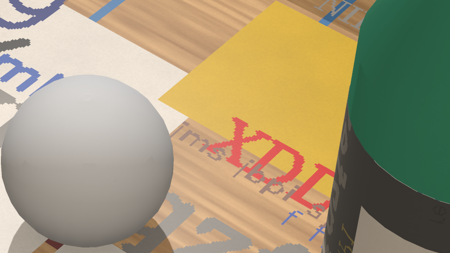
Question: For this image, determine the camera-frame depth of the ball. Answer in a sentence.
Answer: Its depth is about 41.2cm.

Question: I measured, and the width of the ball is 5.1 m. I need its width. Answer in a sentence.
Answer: That 5.1 m doesn't fit this picture. I'd estimate 5.1cm.

